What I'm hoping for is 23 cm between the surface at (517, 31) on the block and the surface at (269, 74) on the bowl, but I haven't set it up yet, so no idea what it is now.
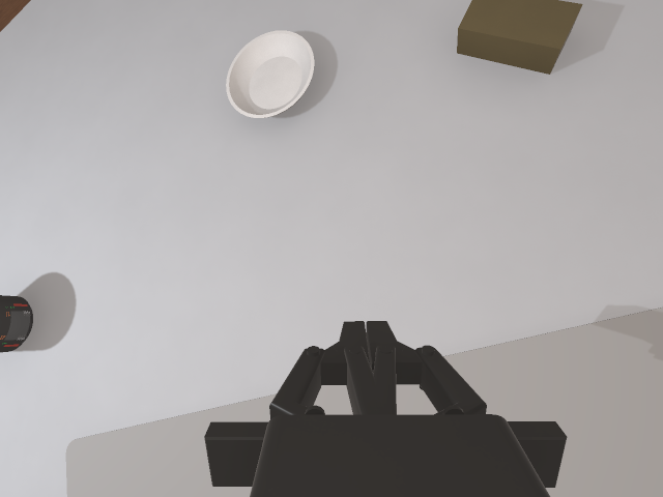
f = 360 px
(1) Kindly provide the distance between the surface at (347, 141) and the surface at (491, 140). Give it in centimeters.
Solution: 10.6 cm
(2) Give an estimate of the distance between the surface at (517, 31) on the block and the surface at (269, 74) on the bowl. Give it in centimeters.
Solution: 19.4 cm
